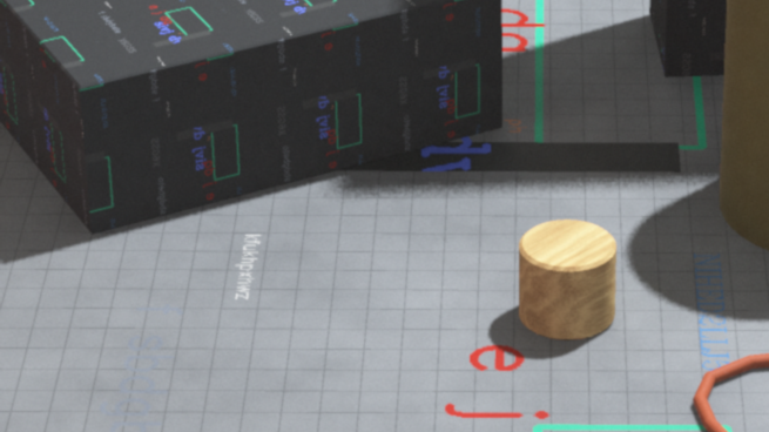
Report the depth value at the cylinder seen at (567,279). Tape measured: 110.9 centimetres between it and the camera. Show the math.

Distance ≈ 110.9 cm, as given
Answer: 110.9 cm
